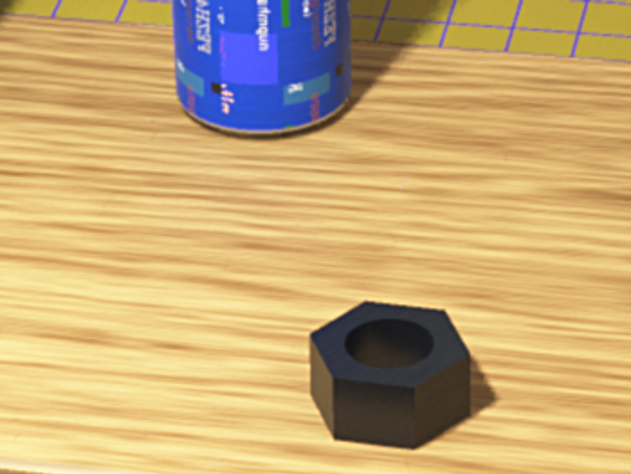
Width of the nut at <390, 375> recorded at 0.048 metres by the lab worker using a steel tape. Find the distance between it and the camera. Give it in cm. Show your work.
True size = 4.8 cm, as given
Opposite edges: (310, 375), (469, 375)
Apparent size = 469 - 310 = 159 px
Focal length ≈ 4220 px
Depth = focal length × true size / apparent size = 4220 × 4.8 / 159 = 127.4 cm
